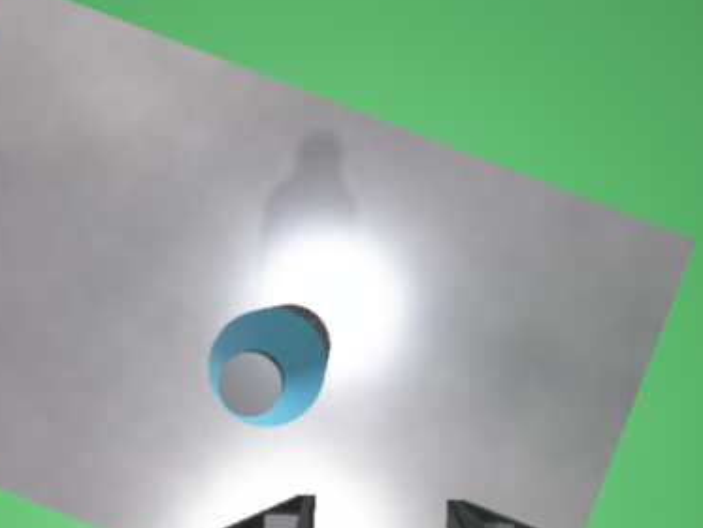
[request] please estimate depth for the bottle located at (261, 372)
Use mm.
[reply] 266 millimeters
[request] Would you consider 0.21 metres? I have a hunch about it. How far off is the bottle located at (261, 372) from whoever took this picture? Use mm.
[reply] 266 millimeters
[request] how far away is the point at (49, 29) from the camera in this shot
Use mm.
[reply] 462 millimeters
